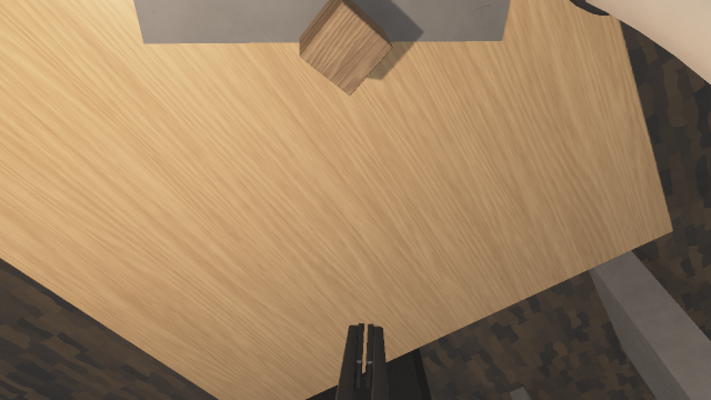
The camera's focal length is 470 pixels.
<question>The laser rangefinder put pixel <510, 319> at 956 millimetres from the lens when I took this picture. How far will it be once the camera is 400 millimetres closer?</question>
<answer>Going by the figure you gave, it's 556 millimetres.</answer>
